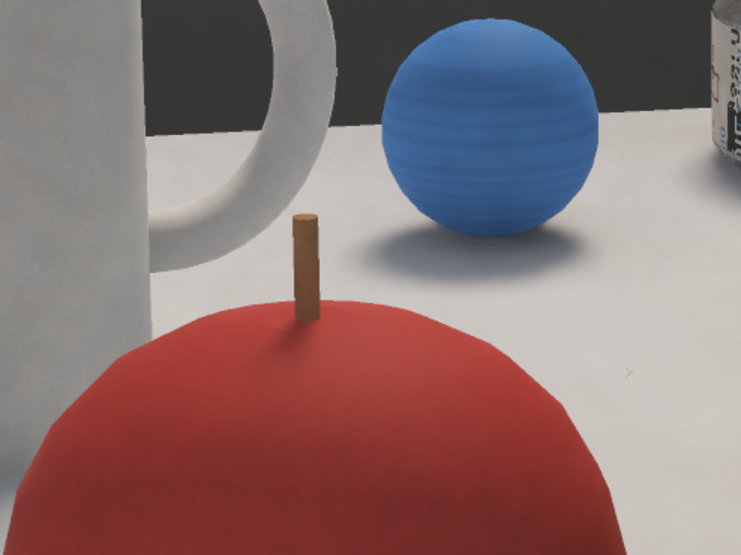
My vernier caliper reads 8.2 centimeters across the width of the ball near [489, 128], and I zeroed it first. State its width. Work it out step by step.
True span ≈ 8.2 cm (as stated)
So the width is 8.2 cm.
